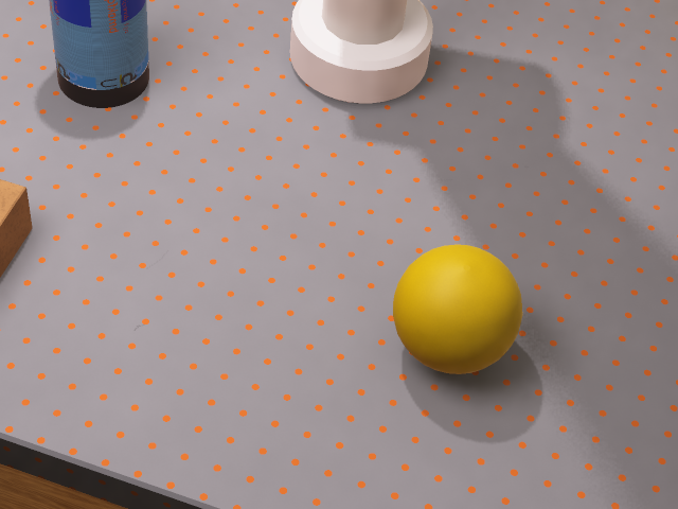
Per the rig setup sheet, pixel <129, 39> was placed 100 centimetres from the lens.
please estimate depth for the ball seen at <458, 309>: about 84.5 centimetres
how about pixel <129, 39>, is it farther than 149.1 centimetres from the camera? no
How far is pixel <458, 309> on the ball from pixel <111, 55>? about 33.5 centimetres
